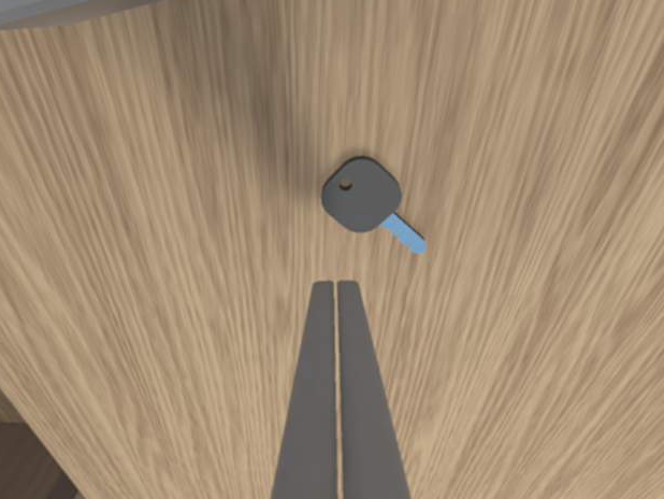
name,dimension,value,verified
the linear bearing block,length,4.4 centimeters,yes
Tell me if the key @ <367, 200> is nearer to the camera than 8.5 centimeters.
No

